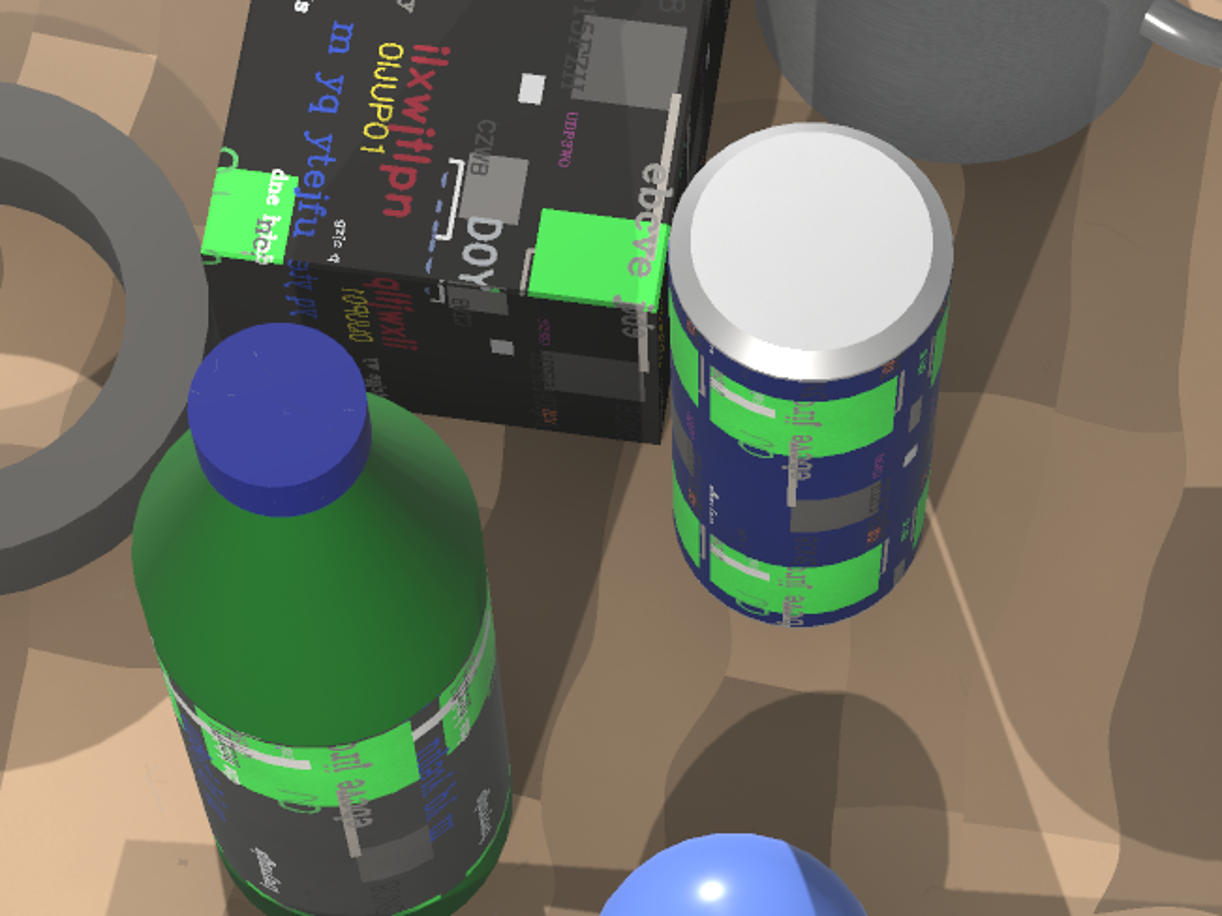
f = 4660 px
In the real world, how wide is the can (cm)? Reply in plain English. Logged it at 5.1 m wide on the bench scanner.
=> It looks closer to 5.1 cm, so I'd double-check that 5.1 m.
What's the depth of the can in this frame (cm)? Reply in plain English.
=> It's 85.6 cm away.
